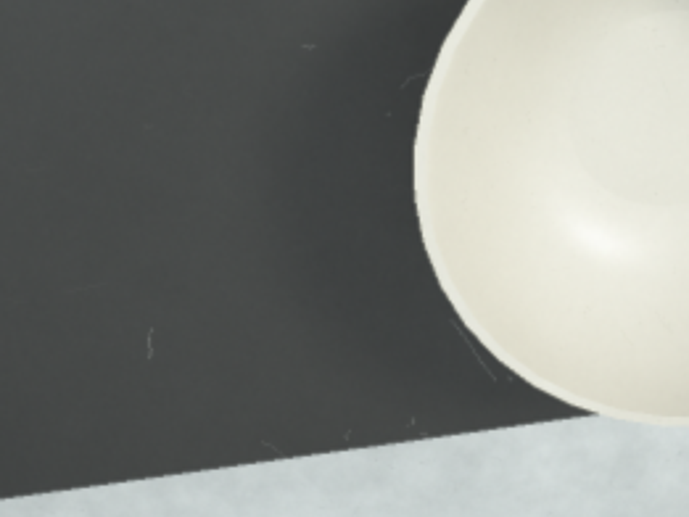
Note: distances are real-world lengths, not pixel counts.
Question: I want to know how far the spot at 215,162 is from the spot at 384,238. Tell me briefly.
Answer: approx 0.058 m

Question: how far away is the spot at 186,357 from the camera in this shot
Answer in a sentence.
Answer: I'd estimate 0.36 m.

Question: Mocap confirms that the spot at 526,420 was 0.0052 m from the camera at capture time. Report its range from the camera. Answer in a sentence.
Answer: It looks closer to 0.361 m, so I'd double-check that 0.0052 m.

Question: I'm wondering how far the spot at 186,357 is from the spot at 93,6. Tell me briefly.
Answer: ~0.118 m

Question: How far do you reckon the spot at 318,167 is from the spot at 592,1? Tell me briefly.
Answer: roughly 0.096 m

